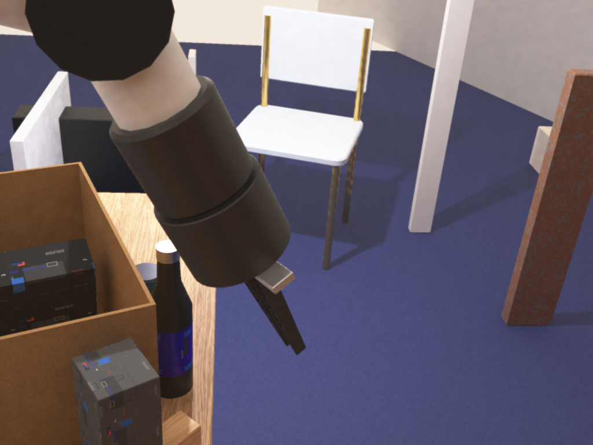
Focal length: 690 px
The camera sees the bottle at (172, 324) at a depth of 89.2 cm.
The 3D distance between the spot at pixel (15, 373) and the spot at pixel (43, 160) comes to 189.5 cm.
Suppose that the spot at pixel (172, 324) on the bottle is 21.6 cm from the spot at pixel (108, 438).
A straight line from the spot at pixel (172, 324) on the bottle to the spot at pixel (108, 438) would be 21.6 cm long.
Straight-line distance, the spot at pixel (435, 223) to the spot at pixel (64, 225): 208.5 cm.
